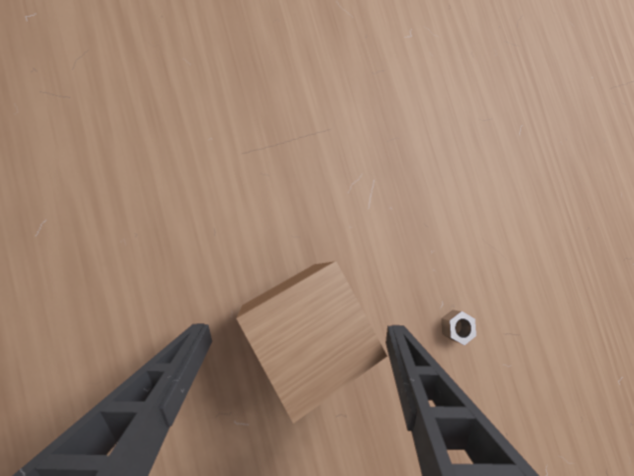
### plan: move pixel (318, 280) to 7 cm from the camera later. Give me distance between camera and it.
8.9 cm

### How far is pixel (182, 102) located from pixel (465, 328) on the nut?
16.2 cm

